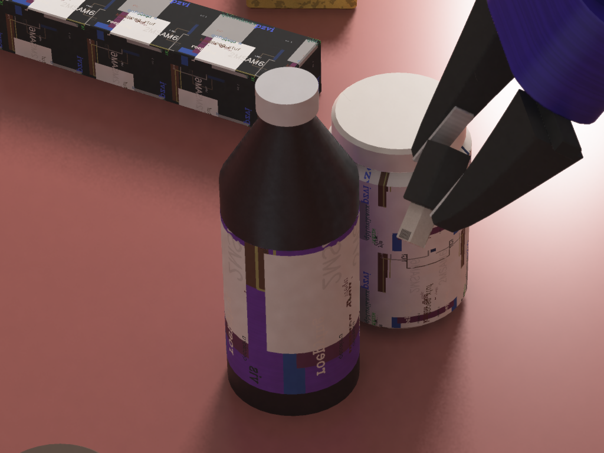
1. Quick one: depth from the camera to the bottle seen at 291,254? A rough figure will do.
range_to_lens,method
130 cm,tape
The scene depth at the bottle seen at 291,254 is 130 cm.
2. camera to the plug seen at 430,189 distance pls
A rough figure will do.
The scene depth at the plug seen at 430,189 is 104 cm.
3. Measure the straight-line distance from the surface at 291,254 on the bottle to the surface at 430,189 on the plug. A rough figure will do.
The straight-line distance between the surface at 291,254 on the bottle and the surface at 430,189 on the plug is 27 cm.
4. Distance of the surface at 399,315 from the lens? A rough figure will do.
The range from the camera to the surface at 399,315 is 141 cm.
